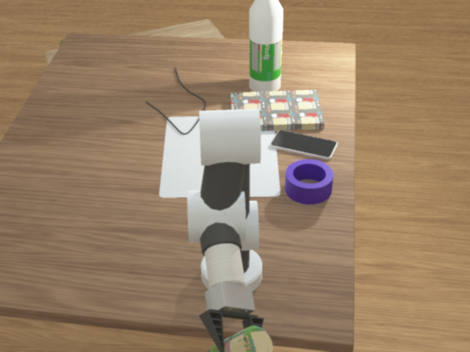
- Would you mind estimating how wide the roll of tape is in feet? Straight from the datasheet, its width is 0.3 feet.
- 0.3 feet wide.
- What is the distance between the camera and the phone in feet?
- Depth: 5.4 feet.
